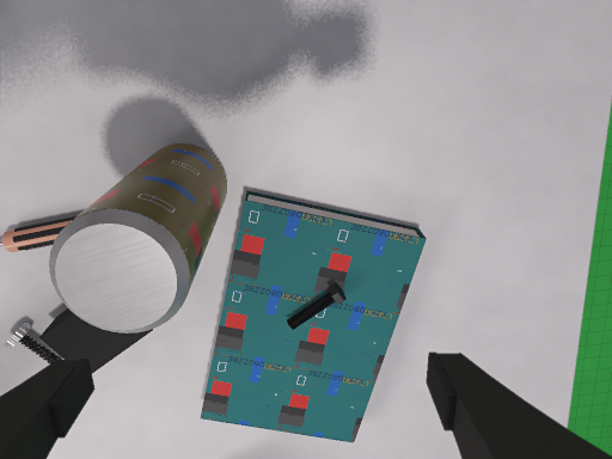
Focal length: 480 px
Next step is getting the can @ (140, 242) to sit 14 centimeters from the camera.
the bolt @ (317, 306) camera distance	30.7 centimeters
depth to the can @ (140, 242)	17.5 centimeters
